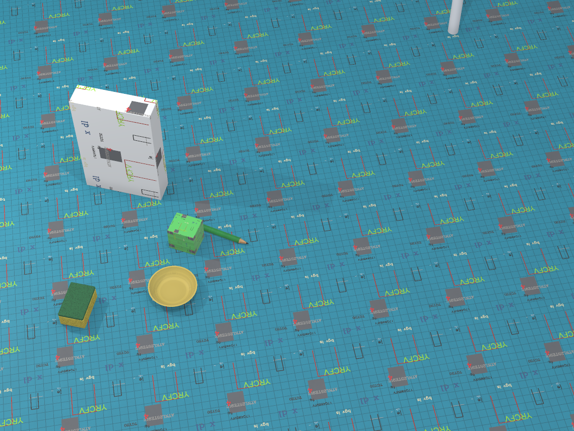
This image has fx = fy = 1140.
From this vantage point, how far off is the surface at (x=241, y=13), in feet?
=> 10.2
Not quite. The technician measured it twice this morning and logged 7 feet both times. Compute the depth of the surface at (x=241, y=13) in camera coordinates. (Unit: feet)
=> 7
